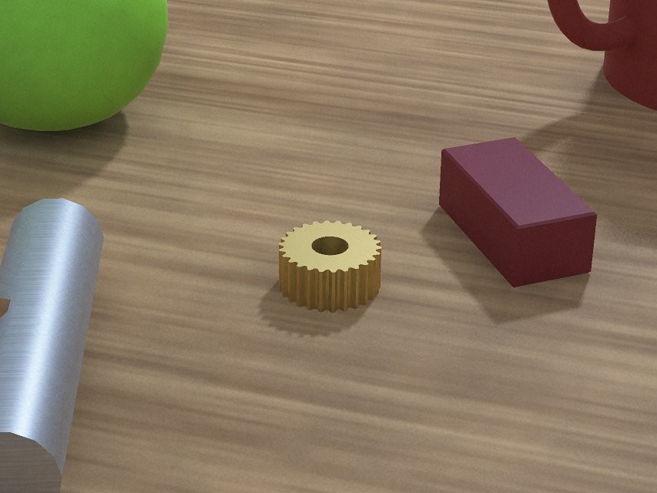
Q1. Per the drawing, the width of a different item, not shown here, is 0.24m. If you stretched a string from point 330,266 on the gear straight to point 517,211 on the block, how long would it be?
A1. about 0.058m

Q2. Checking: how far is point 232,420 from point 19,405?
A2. about 0.061m

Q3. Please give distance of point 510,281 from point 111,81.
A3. about 0.151m

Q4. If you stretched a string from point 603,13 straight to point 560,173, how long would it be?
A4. about 0.146m

